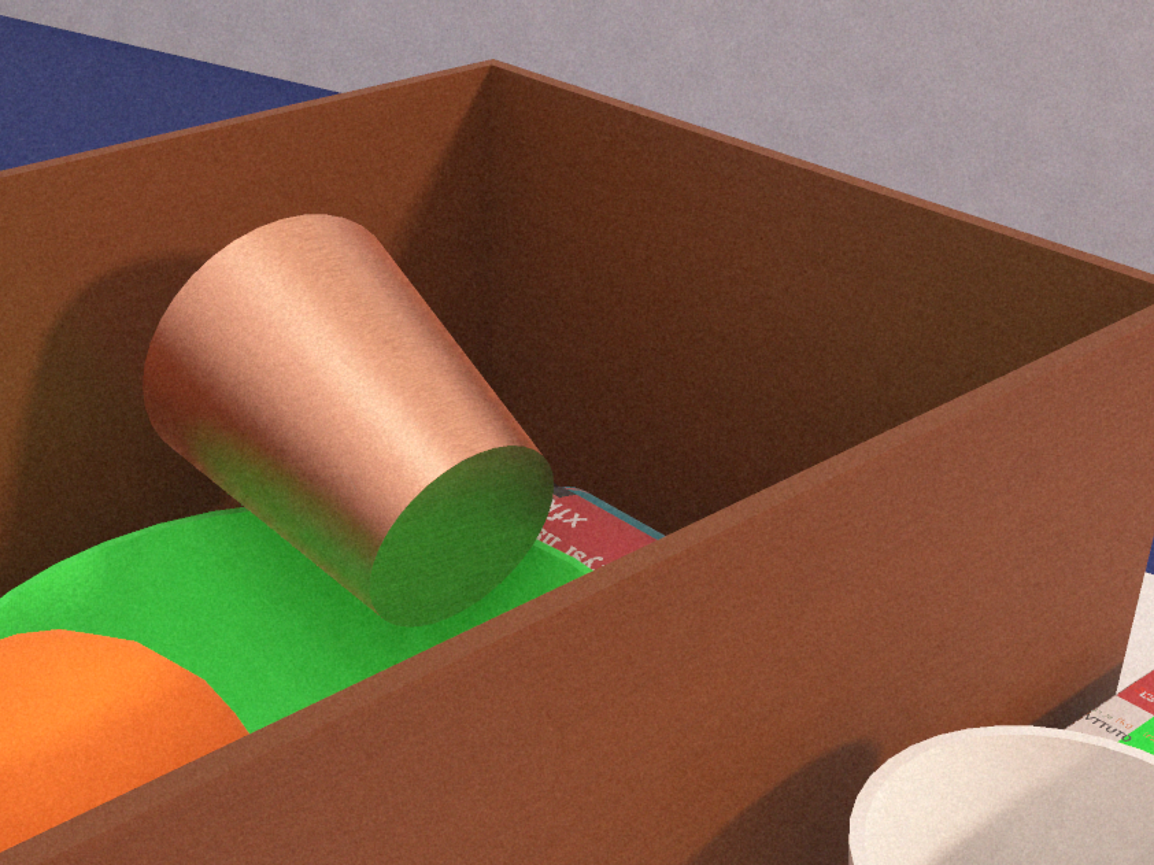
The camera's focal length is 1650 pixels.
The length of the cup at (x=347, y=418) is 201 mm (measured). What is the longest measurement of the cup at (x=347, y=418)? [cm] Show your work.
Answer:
Physical span ~ 20.1 cm (your figure)
So the length is 20.1 cm.
